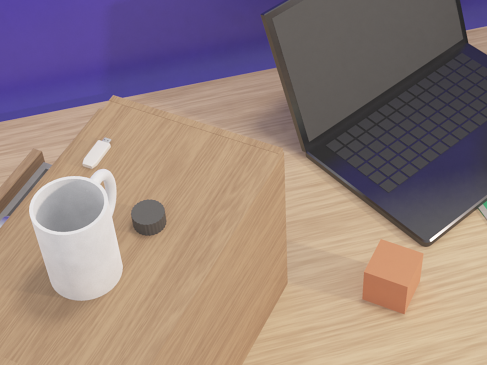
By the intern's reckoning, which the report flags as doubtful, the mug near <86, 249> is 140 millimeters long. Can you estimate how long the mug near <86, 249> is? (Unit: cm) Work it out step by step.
Distance ≈ 88.8 cm
Opposite edges: (67, 176), (94, 298)
Apparent span = √((94 − 67)² + (298 − 176)²) = 125 px
Focal length ≈ 1030 px
Physical span = distance × apparent span ÷ focal length = 88.8 × 125 ÷ 1030 = 10.8 cm
